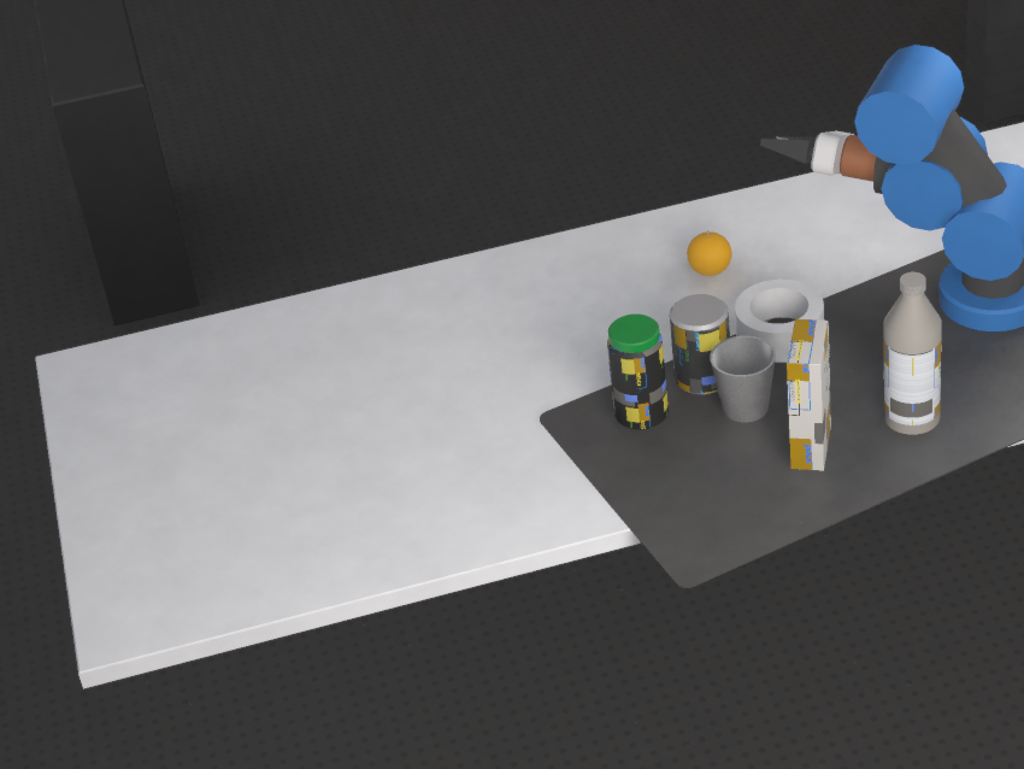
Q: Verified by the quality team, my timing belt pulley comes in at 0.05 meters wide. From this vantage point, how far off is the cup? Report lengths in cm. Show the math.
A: True size ≈ 6.8 cm
Endpoints: (716, 379), (771, 379)
Apparent size = 771 - 716 = 55 px
Focal length ≈ 2190 px
Depth = focal length * true size / apparent size = 2190 * 6.8 / 55 = 270.8 cm
